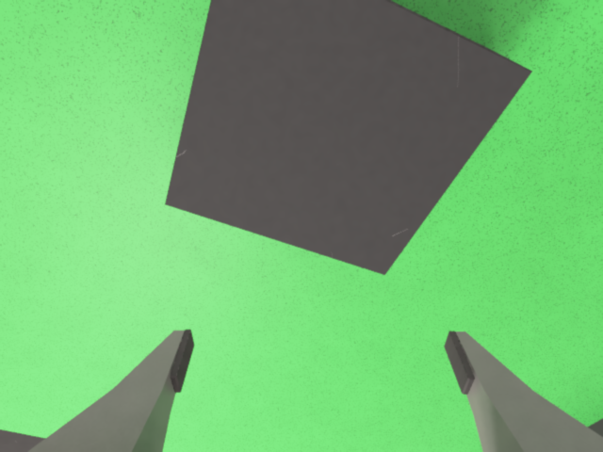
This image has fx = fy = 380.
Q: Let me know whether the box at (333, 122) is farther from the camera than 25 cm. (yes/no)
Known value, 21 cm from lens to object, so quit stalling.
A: no
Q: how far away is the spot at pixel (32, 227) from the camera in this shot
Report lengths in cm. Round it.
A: 32 cm.
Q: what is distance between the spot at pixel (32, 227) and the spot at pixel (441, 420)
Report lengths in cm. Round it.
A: Straight line: 51 cm.
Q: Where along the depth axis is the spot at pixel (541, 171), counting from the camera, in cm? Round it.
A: It's 28 cm away.
